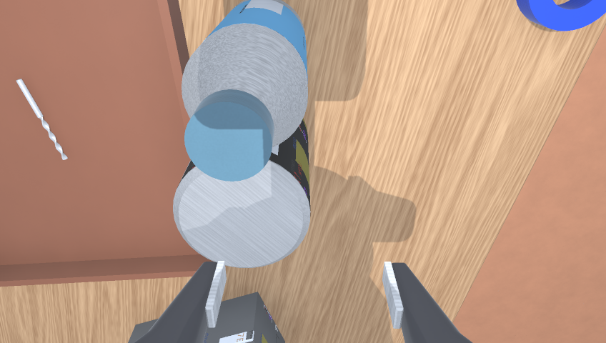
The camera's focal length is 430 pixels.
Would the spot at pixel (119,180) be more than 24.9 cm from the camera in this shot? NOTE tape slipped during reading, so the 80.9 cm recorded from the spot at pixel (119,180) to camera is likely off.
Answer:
yes
